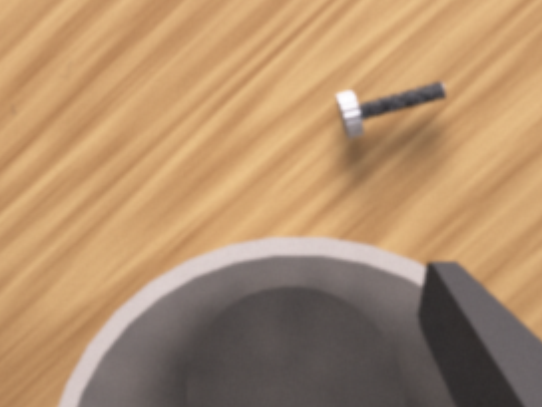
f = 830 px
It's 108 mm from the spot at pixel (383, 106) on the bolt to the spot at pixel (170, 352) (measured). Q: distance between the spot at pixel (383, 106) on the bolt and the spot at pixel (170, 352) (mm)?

108

